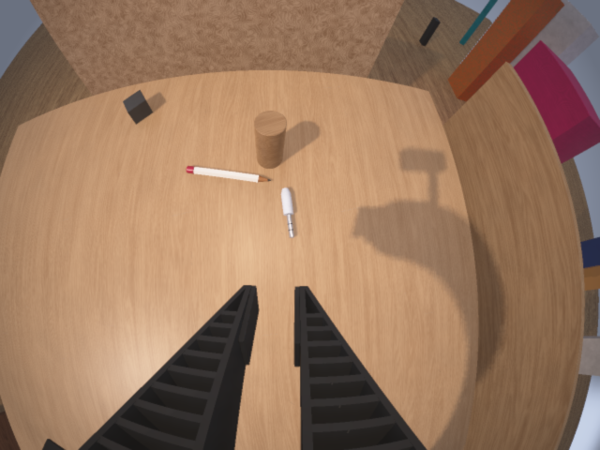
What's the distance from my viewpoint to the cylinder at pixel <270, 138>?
around 25 cm

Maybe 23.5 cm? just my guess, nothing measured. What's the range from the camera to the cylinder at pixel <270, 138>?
around 25 cm

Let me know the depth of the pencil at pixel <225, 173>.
around 30.4 cm

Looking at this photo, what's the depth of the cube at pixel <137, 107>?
around 29 cm

